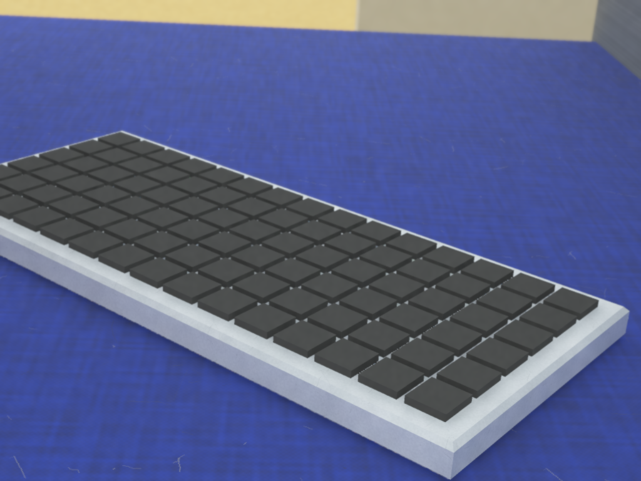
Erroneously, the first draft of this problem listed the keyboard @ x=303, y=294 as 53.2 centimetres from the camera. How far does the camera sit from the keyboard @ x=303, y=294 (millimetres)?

401 millimetres

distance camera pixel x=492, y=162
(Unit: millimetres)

606 millimetres

